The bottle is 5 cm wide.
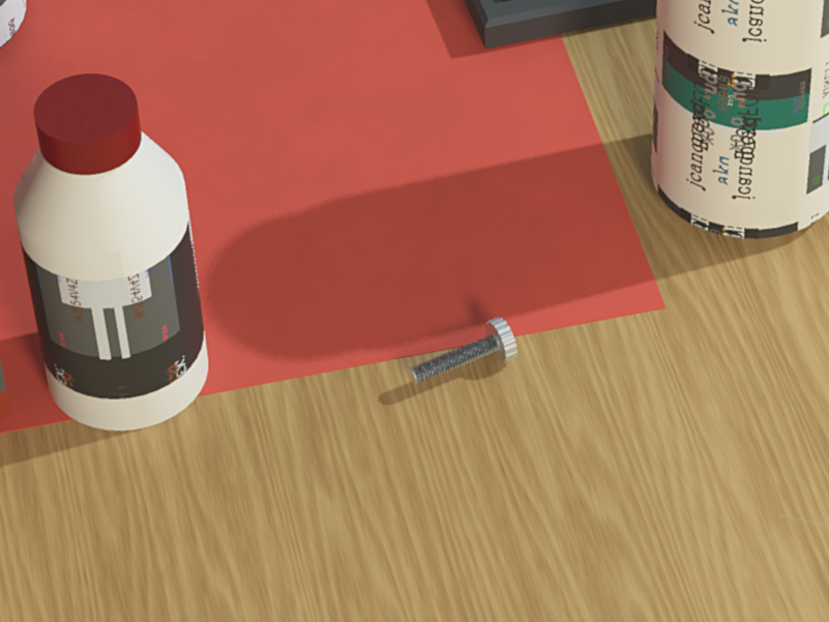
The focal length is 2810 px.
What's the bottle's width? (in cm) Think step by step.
Physical span = 5.0 cm (as stated)
There's nothing to calculate: the width is 5.0 cm.
